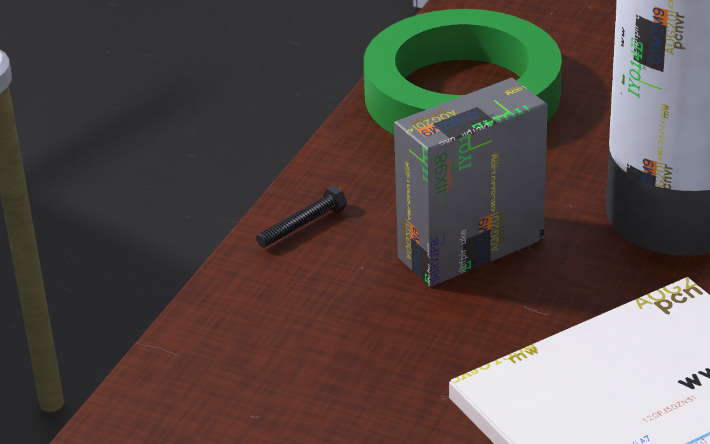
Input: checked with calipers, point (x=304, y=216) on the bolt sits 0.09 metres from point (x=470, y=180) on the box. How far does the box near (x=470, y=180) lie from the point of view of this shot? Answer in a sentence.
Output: It's 0.78 metres away.
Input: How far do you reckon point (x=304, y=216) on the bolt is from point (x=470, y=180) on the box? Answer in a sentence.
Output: It comes to 0.09 metres.
